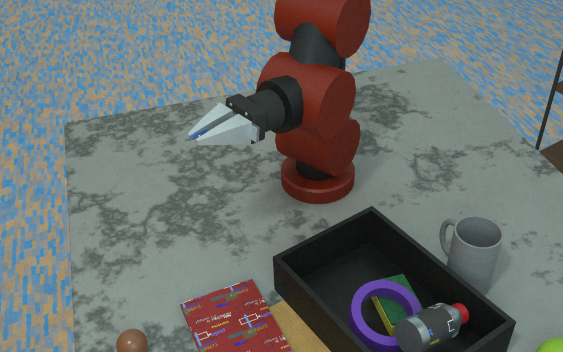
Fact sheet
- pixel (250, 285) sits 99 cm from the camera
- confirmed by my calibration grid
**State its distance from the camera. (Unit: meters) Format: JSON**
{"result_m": 0.99}

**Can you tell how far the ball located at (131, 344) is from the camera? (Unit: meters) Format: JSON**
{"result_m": 0.875}

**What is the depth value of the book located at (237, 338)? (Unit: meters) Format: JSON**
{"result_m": 0.911}

